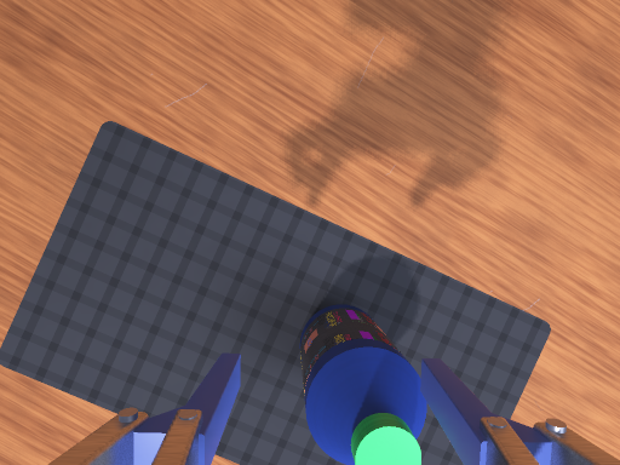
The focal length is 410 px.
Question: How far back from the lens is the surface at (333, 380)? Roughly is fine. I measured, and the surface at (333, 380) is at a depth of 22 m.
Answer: About 22 cm, going by the photo. Is 22 m a typo?

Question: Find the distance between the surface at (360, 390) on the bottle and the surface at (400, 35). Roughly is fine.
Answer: ~28 cm

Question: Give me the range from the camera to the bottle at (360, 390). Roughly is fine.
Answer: ~21 cm

